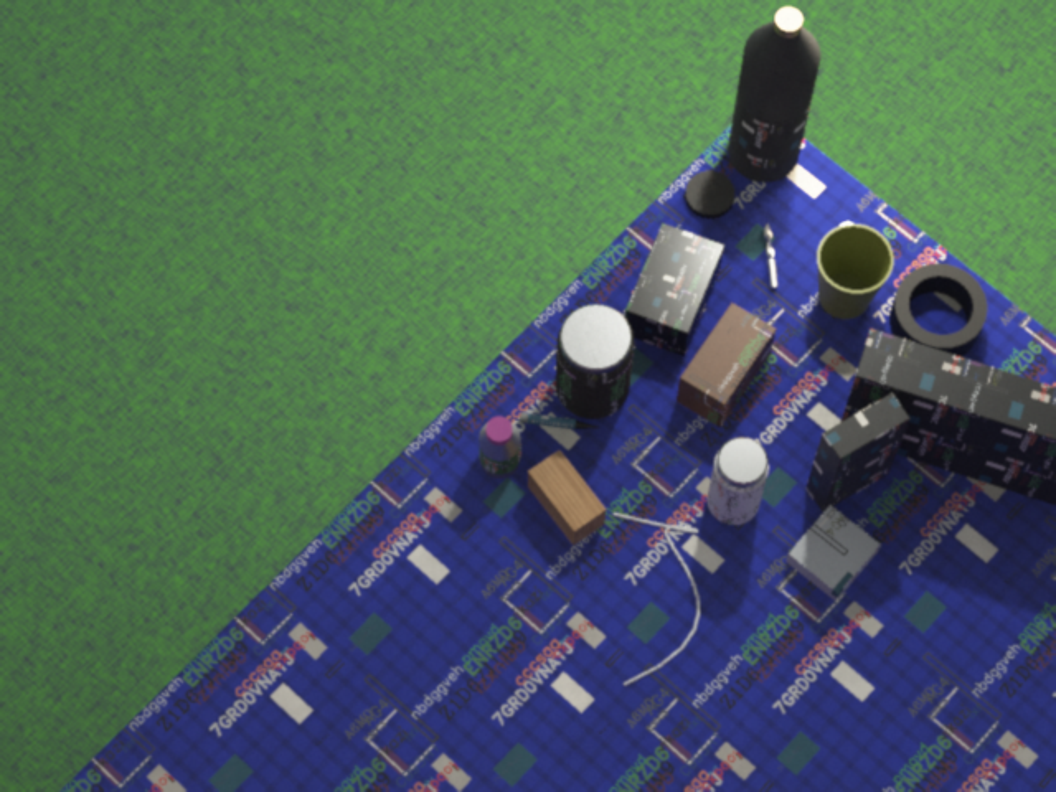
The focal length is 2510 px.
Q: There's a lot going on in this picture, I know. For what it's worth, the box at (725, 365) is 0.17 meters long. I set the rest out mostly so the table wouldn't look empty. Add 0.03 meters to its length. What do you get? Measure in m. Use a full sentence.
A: Going by the figure you gave, it's 0.2 meters.
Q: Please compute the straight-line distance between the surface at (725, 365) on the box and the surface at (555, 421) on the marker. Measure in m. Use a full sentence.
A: The surface at (725, 365) on the box and the surface at (555, 421) on the marker are 0.27 meters apart.
